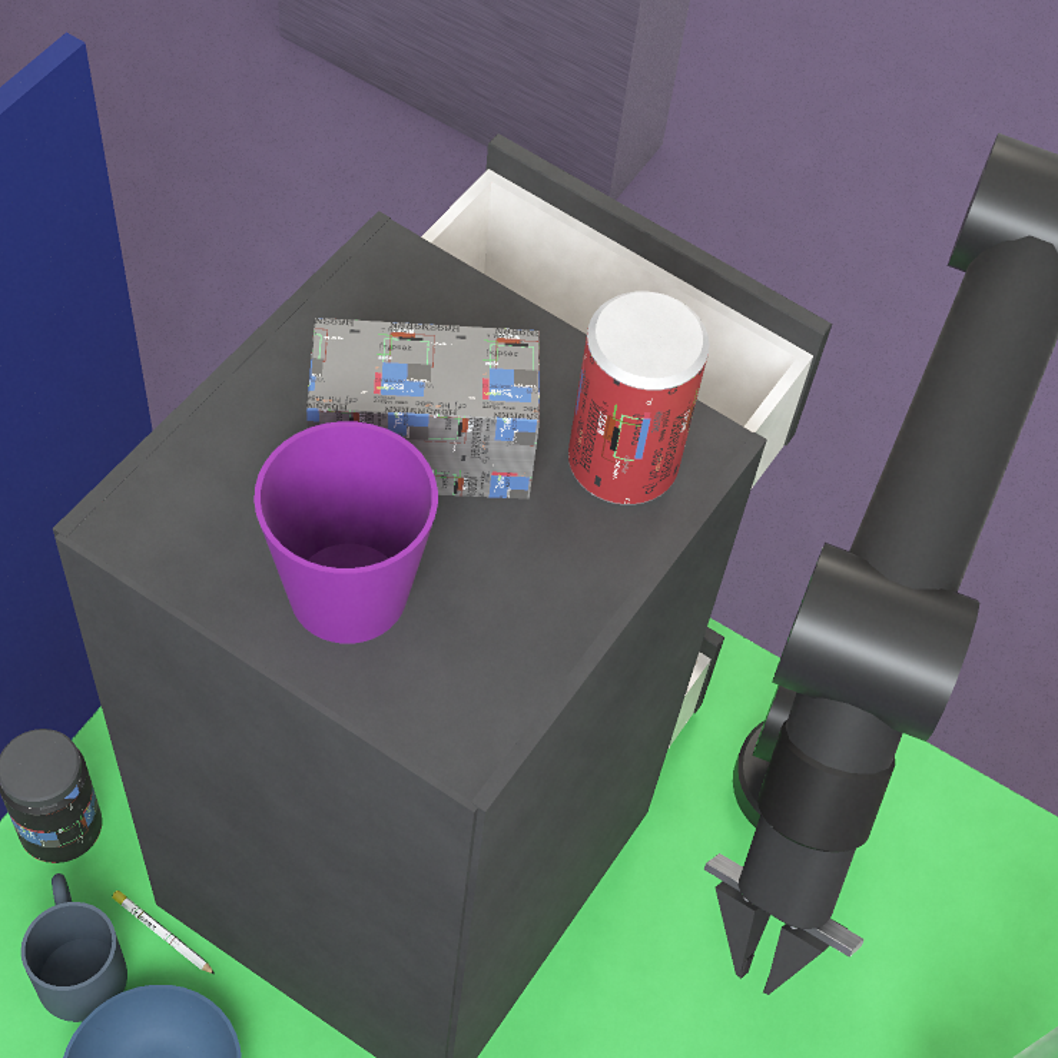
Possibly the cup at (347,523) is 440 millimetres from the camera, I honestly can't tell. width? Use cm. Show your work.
Distance: about 92.4 cm
Opposite edges: (274, 558), (437, 496)
Size in the image = sqrt((437 - 274)^2 + (558 - 496)^2) = 174 px
Focal length: about 1830 px
Physical size = distance * size in the image / focal length = 92.4 * 174 / 1830 = 8.8 cm
